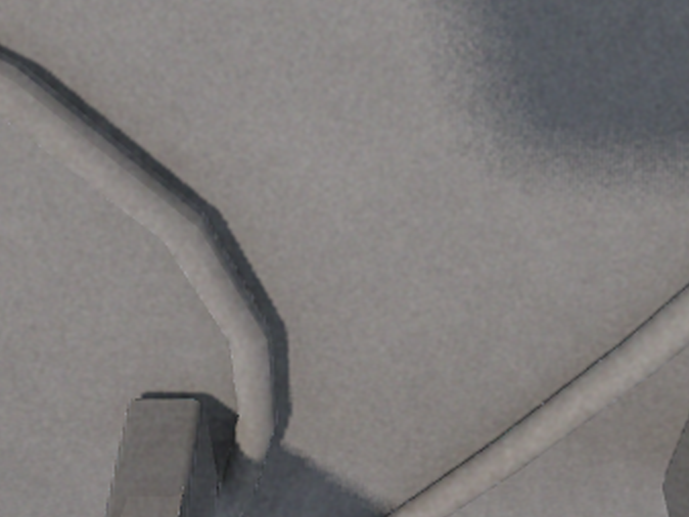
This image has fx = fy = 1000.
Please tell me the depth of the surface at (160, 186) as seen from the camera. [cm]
9.4 cm
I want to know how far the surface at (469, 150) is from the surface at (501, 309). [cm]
2.5 cm
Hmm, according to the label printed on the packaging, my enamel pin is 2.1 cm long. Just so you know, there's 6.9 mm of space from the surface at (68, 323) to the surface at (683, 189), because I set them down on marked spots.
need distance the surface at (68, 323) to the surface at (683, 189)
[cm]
Roughly 6.9 cm. The 6.9 mm figure must have the wrong number or unit.
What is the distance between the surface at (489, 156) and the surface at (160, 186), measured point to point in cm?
3.1 cm
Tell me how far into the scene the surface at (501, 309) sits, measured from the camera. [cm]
11.2 cm
